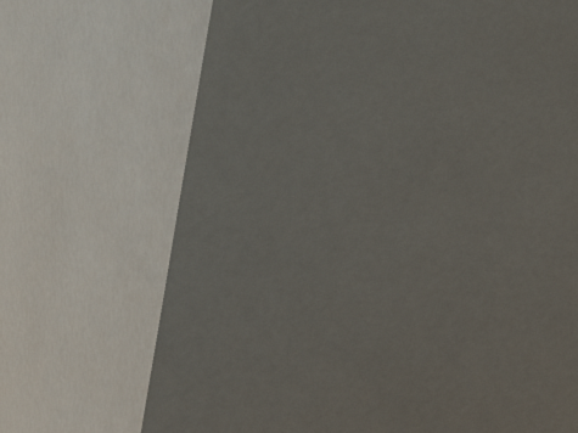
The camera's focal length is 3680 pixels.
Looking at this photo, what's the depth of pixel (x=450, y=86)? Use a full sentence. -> The depth of pixel (x=450, y=86) is 36.8 centimeters.
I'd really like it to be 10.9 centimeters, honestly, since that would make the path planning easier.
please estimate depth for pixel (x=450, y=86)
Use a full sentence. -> Pixel (x=450, y=86) sits 36.8 centimeters from the camera.
